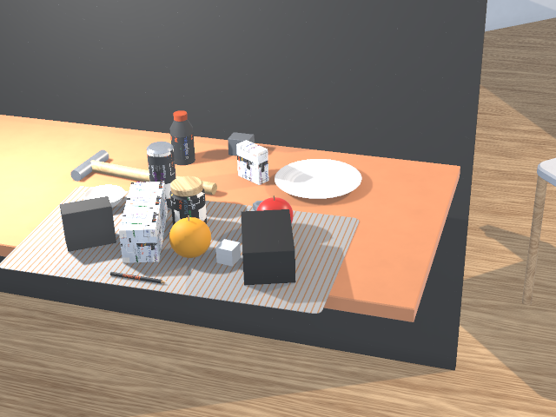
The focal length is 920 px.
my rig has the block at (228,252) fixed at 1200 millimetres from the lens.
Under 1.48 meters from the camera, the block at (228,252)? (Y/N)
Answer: Y
